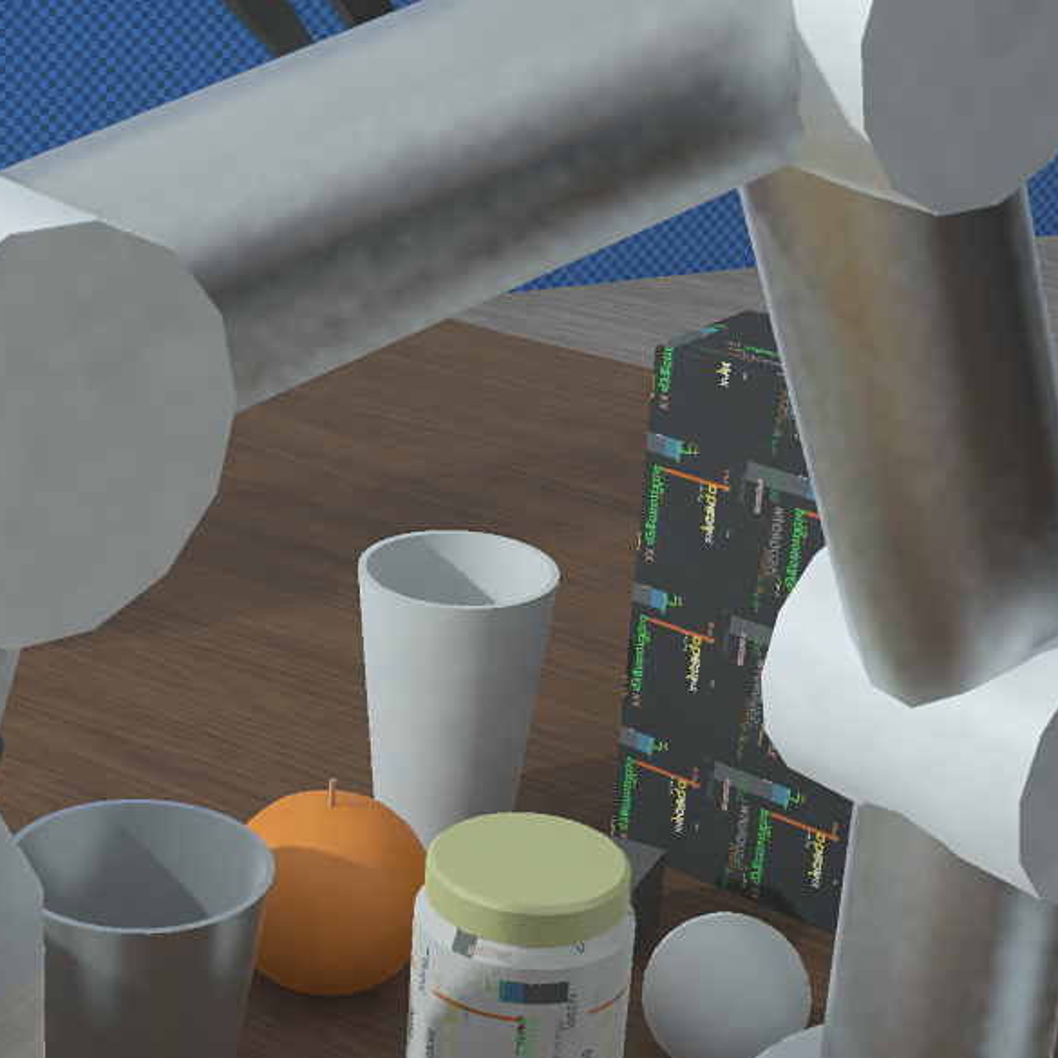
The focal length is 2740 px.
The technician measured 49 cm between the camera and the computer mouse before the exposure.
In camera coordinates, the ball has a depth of 91 cm.
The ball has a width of 6 cm.
